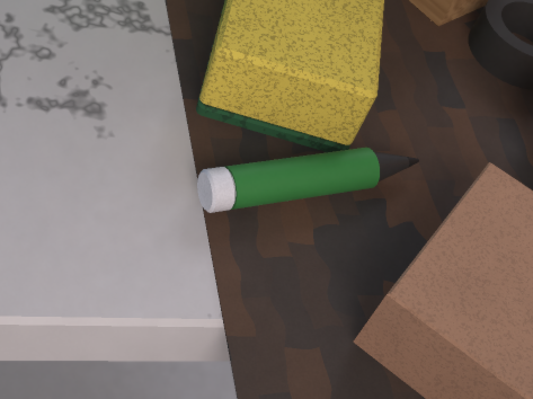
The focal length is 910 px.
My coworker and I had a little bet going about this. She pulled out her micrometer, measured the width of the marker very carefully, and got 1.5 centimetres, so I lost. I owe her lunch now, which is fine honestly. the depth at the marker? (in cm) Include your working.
Actual size = 1.5 cm (your figure)
Opposite edges: (305, 156), (311, 196)
Size in the image = sqrt((311 - 305)^2 + (196 - 156)^2) = 40 px
Depth = focal length * actual size / size in the image = 910 * 1.5 / 40 = 34.1 cm
